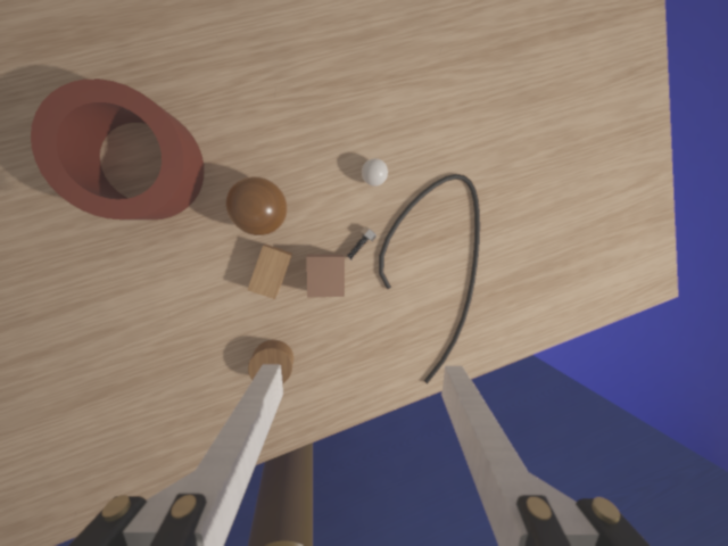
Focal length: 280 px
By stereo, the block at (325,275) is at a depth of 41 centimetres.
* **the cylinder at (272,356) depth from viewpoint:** 42.4 centimetres.
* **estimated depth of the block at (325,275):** 41 centimetres.
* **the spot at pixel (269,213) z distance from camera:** 35.2 centimetres.
